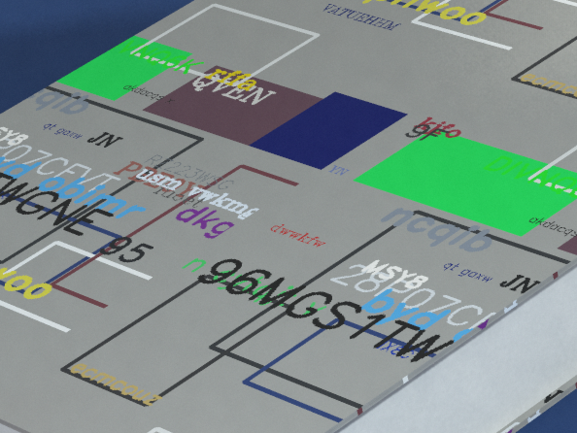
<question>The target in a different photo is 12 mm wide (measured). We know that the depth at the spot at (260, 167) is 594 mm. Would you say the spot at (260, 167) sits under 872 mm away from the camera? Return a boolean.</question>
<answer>True</answer>
